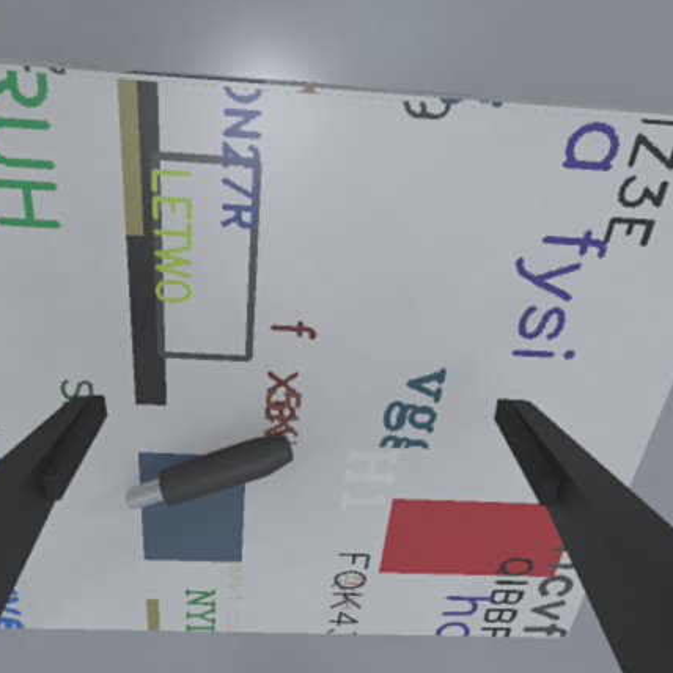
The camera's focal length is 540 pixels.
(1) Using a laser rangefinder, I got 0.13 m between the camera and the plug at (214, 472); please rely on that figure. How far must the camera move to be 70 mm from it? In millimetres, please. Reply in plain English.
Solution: That comes to 60 mm.
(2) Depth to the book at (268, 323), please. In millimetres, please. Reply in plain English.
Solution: That's 122 mm.
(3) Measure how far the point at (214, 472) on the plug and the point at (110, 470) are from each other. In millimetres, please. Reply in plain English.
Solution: I get 30 mm.
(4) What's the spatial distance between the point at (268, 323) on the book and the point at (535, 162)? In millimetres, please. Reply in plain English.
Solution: Straight line: 65 mm.
